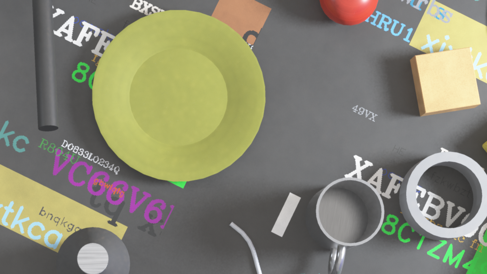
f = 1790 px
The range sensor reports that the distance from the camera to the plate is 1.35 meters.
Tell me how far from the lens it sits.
1.35 meters

